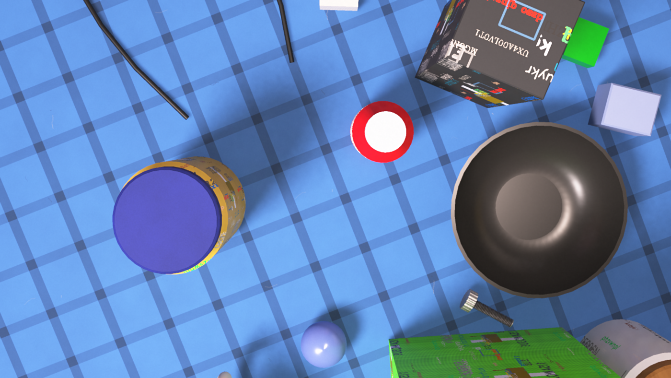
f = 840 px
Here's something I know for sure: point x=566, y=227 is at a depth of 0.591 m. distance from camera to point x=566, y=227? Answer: 0.591 m
